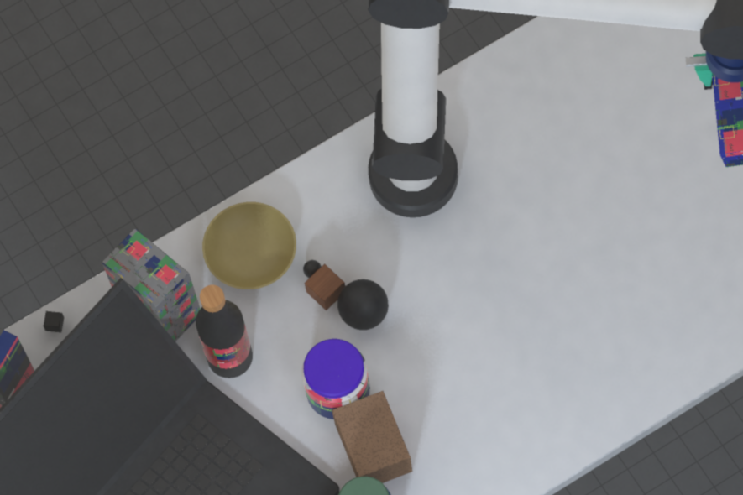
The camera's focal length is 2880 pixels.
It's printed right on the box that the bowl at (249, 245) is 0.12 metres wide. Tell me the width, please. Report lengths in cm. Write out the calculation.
Real span = 12.0 cm (your figure)
There's nothing to calculate: the width is 12.0 cm.
